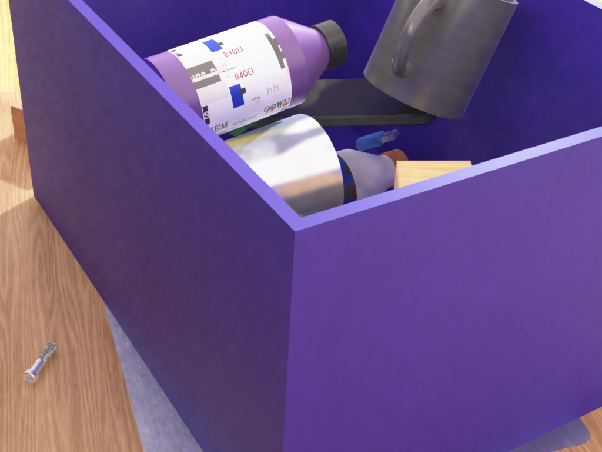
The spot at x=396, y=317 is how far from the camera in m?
0.473 m

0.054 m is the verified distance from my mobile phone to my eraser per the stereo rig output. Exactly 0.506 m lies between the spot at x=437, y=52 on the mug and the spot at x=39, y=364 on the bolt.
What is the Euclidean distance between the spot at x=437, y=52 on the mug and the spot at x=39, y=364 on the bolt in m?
0.506 m

